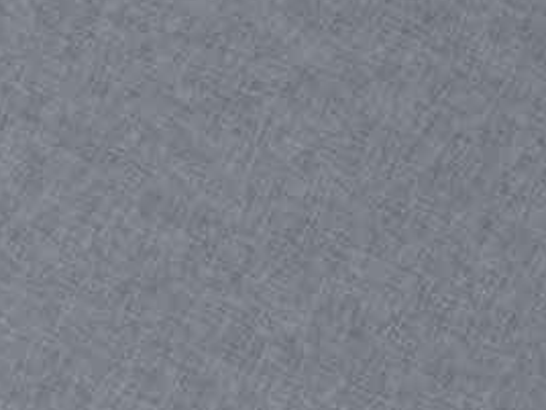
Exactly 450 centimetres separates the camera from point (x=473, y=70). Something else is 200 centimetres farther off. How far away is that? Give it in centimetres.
650 centimetres.
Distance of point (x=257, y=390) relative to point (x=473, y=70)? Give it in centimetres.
66 centimetres.
